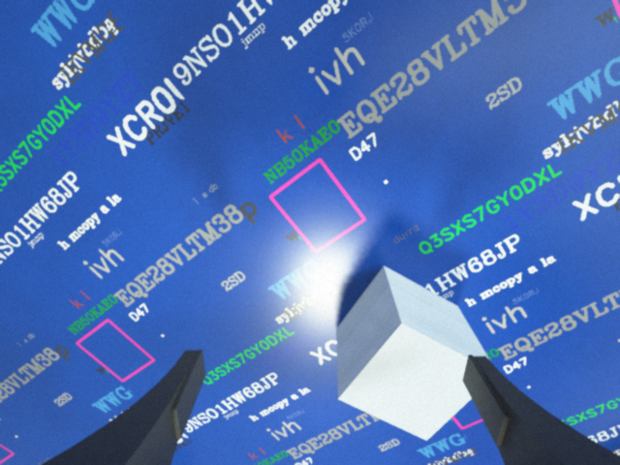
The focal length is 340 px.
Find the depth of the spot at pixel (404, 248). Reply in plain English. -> 19.1 cm.
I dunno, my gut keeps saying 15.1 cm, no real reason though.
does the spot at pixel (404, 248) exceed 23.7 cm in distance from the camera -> no
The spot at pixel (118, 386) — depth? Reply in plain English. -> Close to 24.3 cm.
